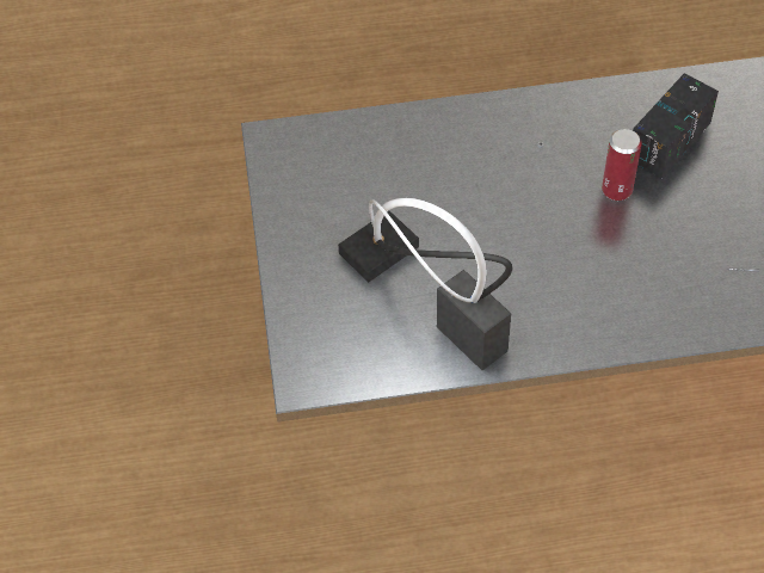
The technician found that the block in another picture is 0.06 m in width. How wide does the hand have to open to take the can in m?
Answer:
Approximately 0.05 m
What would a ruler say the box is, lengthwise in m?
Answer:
Approximately 0.18 m
